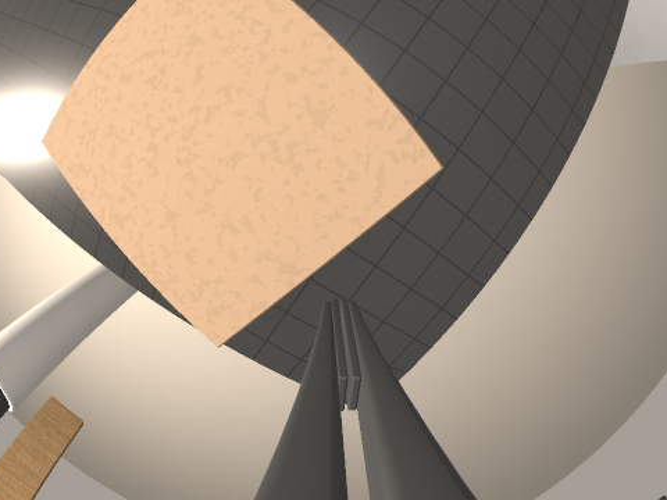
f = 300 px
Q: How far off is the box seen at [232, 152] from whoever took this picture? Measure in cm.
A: 8.3 cm.
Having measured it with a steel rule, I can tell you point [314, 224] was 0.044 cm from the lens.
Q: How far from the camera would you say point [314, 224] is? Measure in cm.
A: It looks closer to 9.1 cm, so I'd double-check that 0.044 cm.
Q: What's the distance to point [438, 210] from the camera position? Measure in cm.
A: 12.8 cm.
